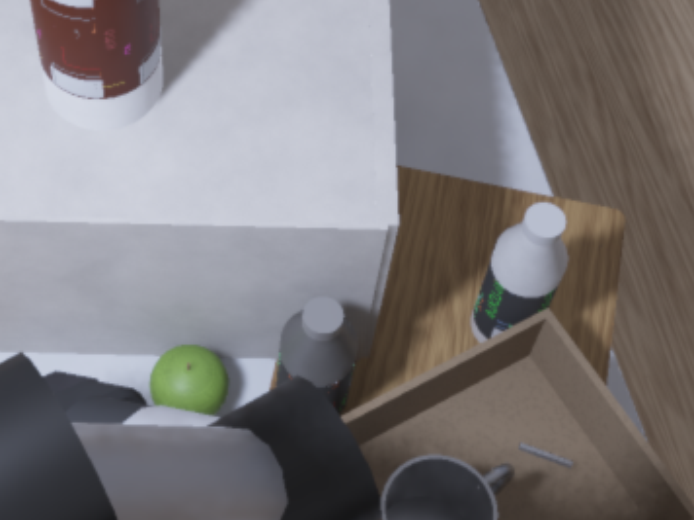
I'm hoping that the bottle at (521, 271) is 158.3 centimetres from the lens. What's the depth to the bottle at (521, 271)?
112 centimetres
